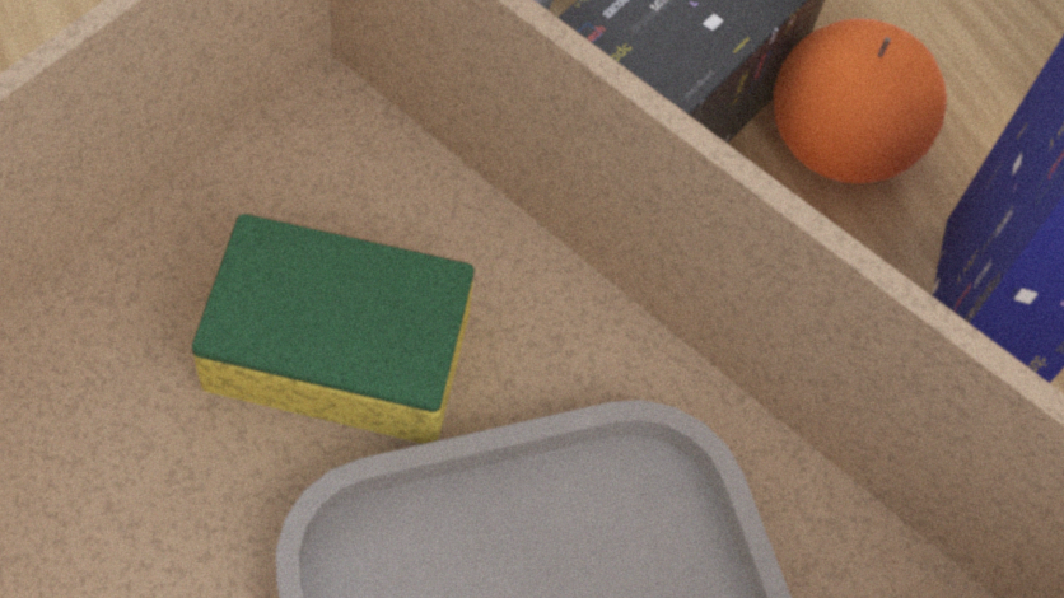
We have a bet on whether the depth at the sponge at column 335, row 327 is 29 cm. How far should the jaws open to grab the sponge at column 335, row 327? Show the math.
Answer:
Depth ≈ 55.0 cm
Endpoints: (209, 297), (458, 356)
Size in pixels = √((458 - 209)² + (356 - 297)²) = 256 px
Focal length ≈ 1490 px
Actual size = depth · size in pixels / focal length = 55.0 · 256 / 1490 = 9.4 cm
